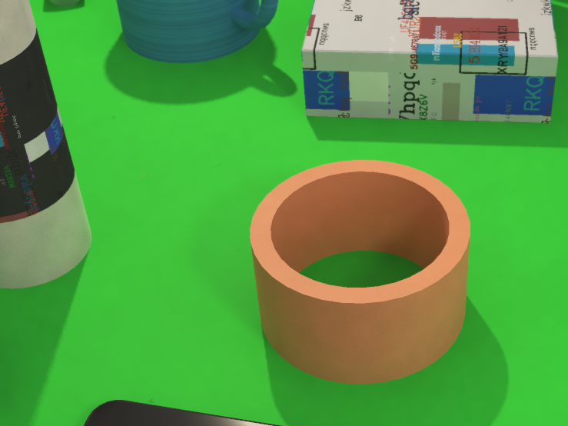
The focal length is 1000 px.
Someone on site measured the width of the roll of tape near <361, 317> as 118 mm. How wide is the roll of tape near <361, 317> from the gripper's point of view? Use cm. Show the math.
True size ≈ 11.8 cm (from the question)
So the width is 11.8 cm.
